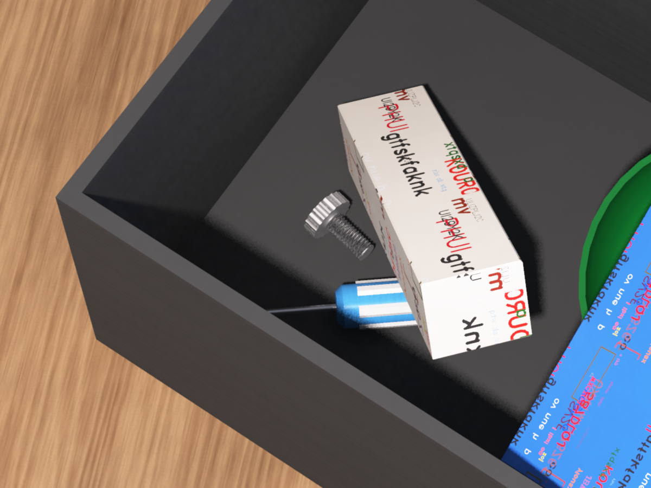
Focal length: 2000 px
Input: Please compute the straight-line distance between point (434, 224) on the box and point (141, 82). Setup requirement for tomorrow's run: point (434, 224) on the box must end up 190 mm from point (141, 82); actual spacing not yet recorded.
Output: They're about 215 mm apart.
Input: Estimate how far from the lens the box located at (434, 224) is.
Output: Somewhere near 846 mm.
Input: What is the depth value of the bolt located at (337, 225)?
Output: Roughly 947 mm from the viewpoint.
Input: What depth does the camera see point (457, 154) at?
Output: I'd say 895 mm.
